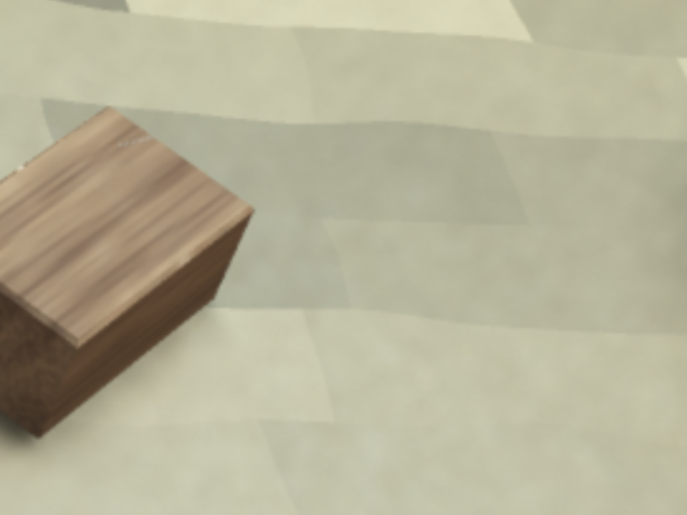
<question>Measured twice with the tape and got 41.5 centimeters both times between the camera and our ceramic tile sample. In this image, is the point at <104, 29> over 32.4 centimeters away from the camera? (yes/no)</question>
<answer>Yes</answer>
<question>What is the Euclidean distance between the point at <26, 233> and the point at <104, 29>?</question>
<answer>6.5 centimeters</answer>
